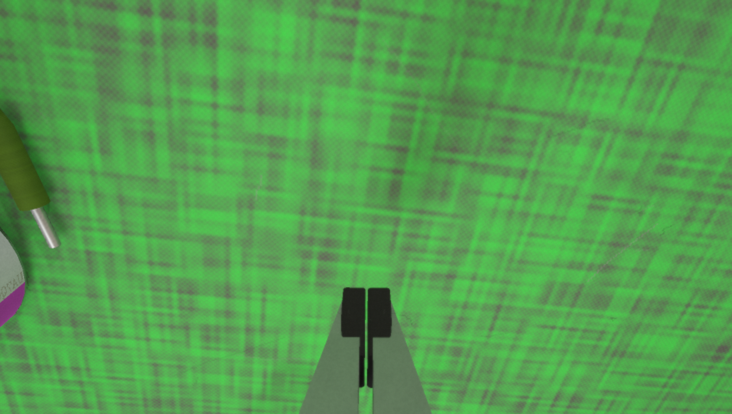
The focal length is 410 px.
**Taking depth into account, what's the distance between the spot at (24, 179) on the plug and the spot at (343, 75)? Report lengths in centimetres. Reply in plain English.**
Measured in 3D, the distance from the spot at (24, 179) on the plug to the spot at (343, 75) is 11.7 centimetres.

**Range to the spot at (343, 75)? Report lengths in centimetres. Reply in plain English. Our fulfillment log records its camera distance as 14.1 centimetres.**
Along the camera's viewing axis, the spot at (343, 75) is 14.1 centimetres out.

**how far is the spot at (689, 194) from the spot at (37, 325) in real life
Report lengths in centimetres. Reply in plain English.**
A straight line from the spot at (37, 325) to the spot at (689, 194) would be 28.1 centimetres long.

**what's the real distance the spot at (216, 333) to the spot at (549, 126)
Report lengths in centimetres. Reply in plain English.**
The 3D distance between the spot at (216, 333) and the spot at (549, 126) comes to 16.5 centimetres.

